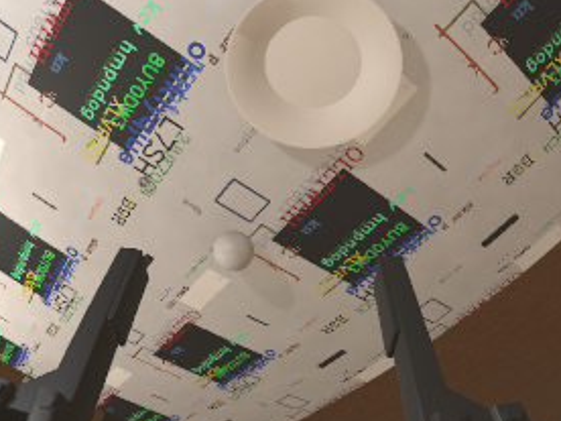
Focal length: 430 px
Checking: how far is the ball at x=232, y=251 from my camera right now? 49.3 centimetres
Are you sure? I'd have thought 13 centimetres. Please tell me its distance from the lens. 49.3 centimetres
